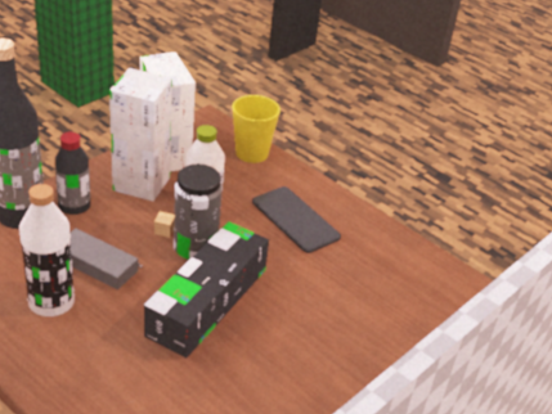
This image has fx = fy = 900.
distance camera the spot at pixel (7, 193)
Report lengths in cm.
134.4 centimeters
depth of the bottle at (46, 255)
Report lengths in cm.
118 centimeters
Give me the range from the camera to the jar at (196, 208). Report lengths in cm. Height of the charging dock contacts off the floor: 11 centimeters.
129.7 centimeters
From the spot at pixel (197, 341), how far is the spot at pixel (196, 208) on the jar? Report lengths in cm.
19.6 centimeters
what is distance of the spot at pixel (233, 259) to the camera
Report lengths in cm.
128.4 centimeters
